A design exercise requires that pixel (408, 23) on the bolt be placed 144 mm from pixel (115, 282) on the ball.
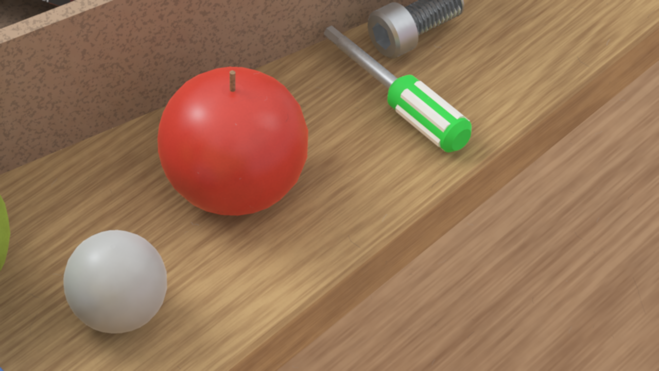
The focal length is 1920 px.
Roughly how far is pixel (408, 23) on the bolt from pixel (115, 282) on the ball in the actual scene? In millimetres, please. 221
